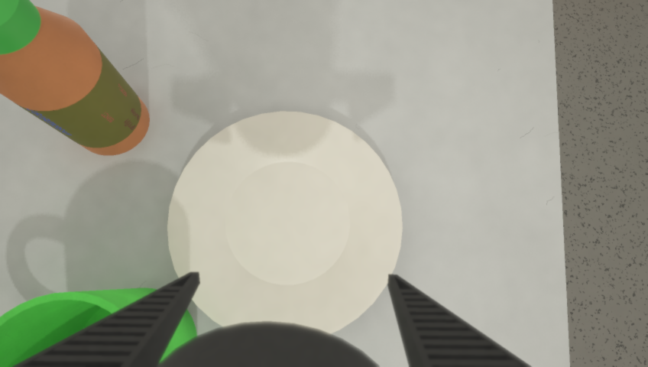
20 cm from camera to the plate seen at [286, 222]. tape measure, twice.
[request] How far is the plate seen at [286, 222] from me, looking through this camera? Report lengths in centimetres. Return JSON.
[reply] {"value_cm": 20}
